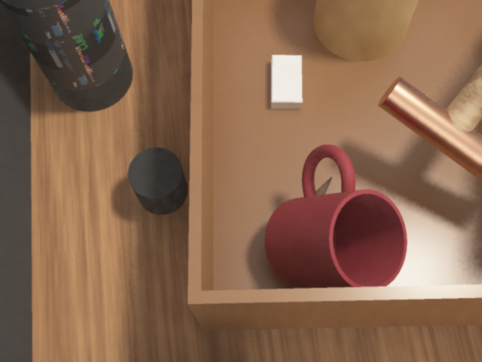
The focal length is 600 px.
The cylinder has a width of 0.042 meters.
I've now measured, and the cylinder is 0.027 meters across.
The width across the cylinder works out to 0.027 meters.
